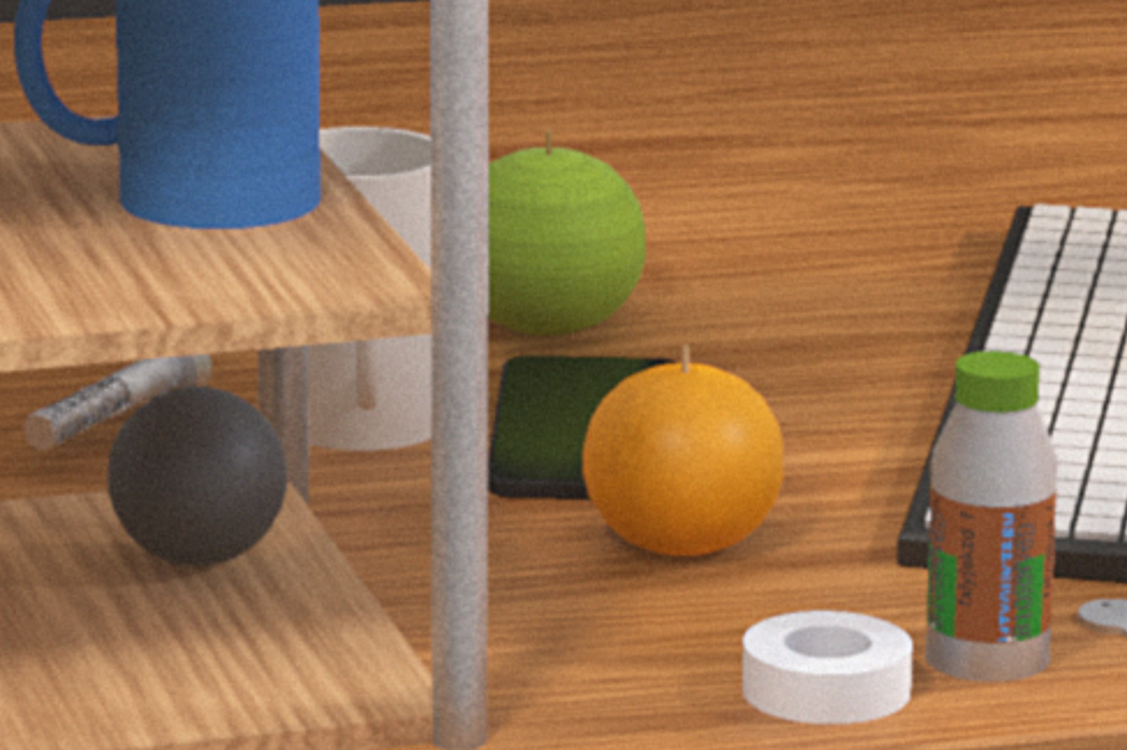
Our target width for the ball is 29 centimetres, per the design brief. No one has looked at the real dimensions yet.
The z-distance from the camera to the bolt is 214 centimetres.
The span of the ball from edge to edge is 7 centimetres.
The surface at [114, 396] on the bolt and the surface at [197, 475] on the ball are 20 centimetres apart.
